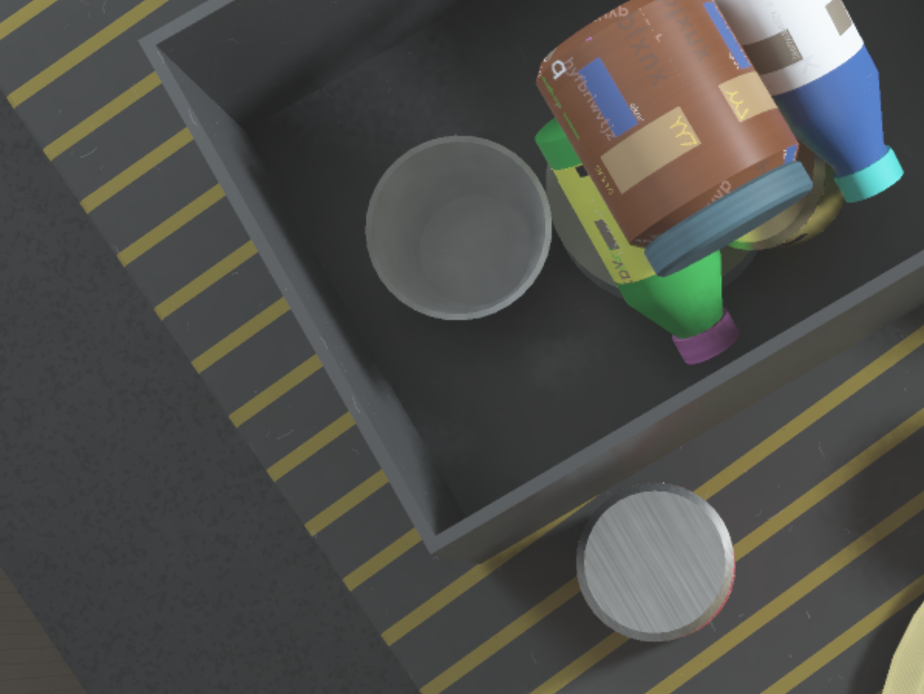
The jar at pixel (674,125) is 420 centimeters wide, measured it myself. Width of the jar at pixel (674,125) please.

420 centimeters can't be right. It looks like about 8.6 centimeters.

